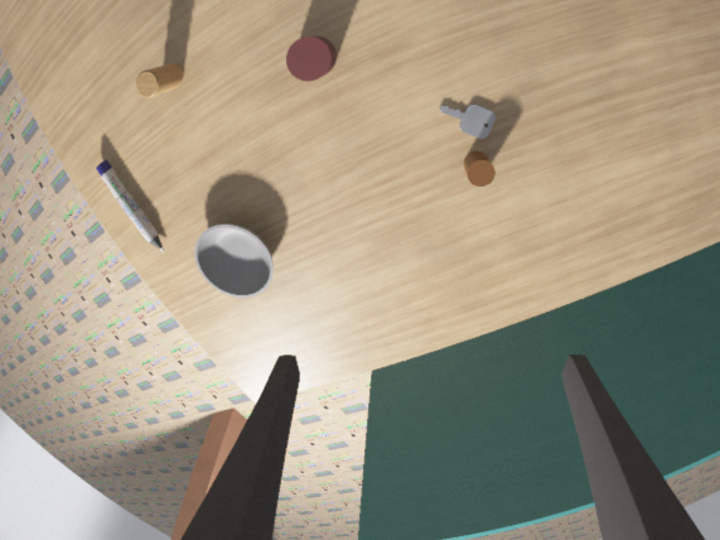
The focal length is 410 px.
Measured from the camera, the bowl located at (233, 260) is 404 mm away.
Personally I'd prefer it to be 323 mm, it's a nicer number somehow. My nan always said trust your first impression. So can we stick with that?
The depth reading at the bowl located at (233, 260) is 404 mm.
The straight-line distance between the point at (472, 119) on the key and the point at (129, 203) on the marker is 338 mm.
